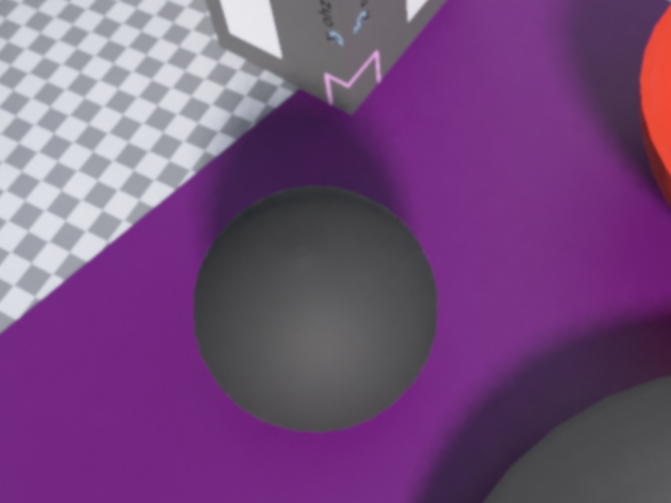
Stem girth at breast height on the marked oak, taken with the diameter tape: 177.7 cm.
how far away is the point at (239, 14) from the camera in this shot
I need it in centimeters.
29.1
